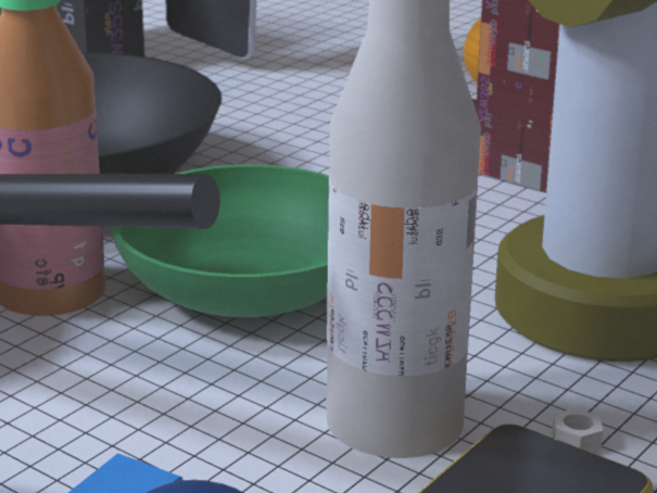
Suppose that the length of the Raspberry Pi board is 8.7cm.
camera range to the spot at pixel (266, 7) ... 121.6cm
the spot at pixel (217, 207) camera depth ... 56cm
